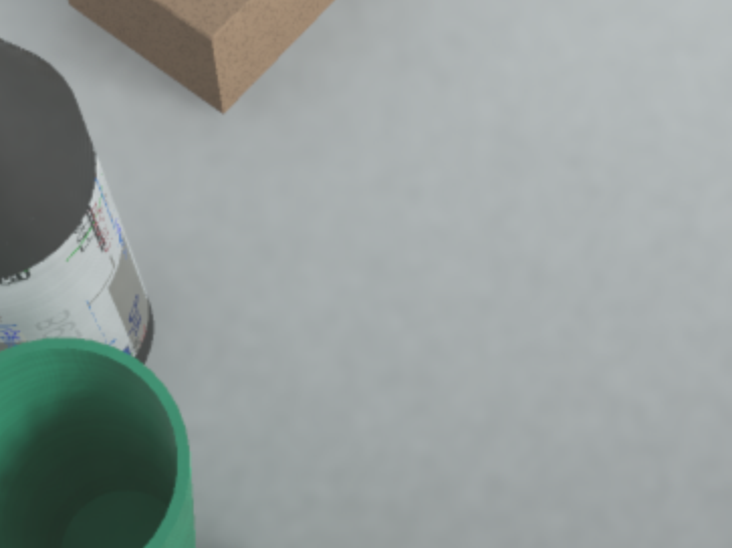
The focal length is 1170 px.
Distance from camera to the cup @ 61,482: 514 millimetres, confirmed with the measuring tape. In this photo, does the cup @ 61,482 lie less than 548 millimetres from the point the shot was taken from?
Yes

